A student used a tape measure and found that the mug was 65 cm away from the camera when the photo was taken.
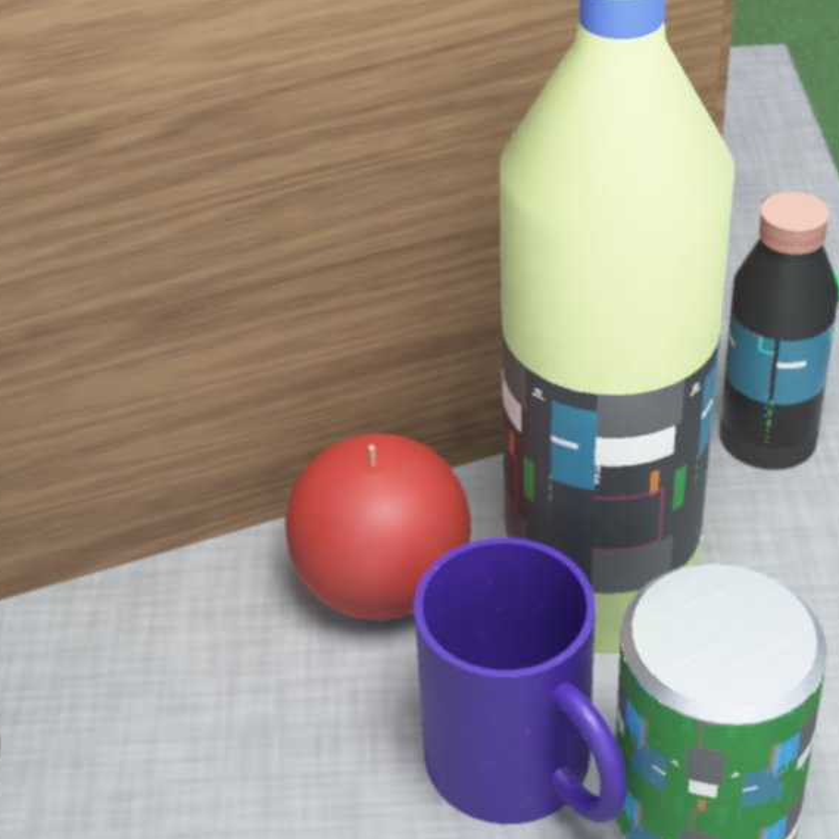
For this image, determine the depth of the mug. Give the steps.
Distance = 65.0 cm (as stated)
Answer: 65.0 cm
